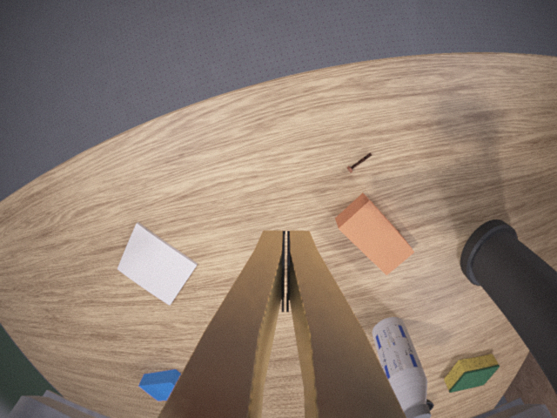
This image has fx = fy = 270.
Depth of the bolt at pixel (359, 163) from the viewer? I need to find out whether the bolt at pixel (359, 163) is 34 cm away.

24.9 cm.

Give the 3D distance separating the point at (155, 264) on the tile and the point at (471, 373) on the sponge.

53.7 cm.

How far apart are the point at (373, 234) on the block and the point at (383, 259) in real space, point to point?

3.2 cm.

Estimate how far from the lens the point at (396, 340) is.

28.6 cm.

